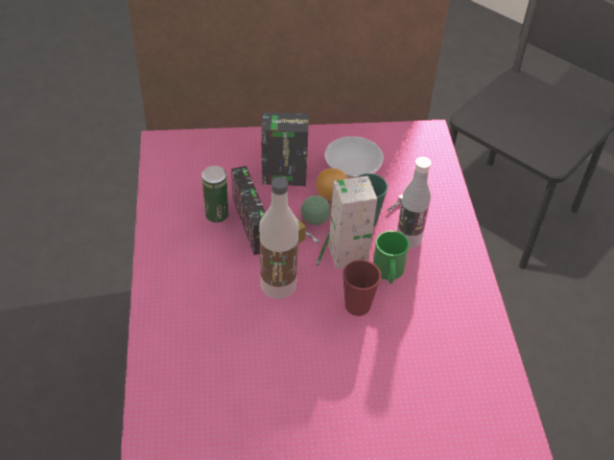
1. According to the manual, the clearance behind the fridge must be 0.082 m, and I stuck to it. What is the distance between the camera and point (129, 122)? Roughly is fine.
3.4 m.
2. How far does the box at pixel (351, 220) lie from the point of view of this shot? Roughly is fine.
1.6 m.
